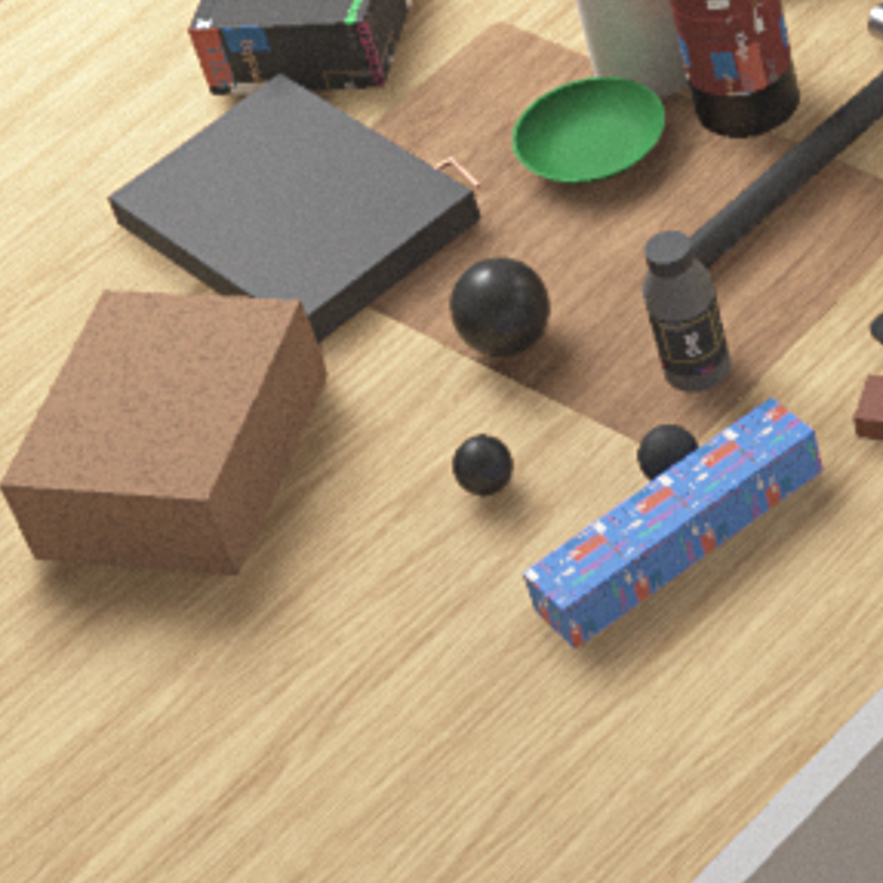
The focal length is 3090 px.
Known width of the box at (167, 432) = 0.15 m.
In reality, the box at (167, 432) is 0.15 m wide.
